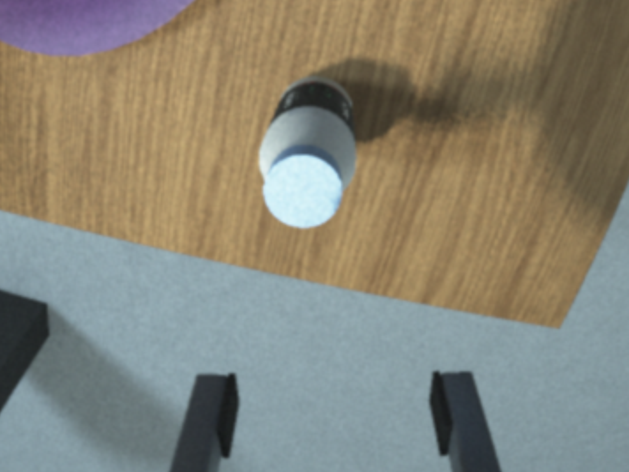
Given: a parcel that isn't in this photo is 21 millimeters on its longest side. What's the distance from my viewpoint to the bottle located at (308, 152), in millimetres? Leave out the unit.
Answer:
212
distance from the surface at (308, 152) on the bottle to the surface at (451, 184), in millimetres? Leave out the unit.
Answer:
150
